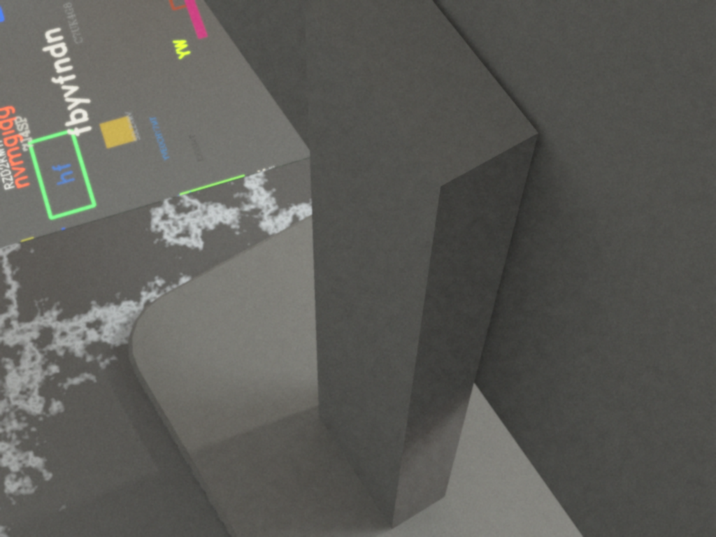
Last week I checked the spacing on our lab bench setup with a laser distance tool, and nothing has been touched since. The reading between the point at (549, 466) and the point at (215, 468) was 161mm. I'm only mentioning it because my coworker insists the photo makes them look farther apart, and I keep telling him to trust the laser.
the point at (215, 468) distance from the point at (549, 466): 161mm
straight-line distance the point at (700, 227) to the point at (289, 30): 177mm
